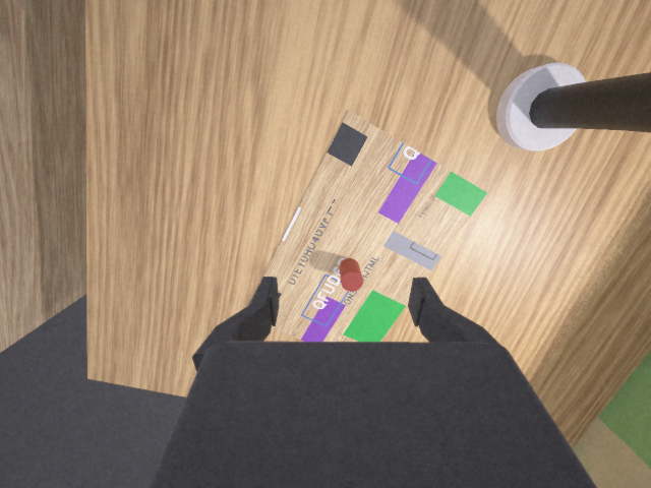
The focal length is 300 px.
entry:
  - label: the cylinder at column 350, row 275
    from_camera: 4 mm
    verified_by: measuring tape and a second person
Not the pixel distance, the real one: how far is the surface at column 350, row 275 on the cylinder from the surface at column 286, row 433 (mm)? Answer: 312 mm
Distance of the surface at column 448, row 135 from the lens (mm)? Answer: 361 mm
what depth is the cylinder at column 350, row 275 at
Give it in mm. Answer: That 4 mm doesn't fit this picture. I'd estimate 374 mm.
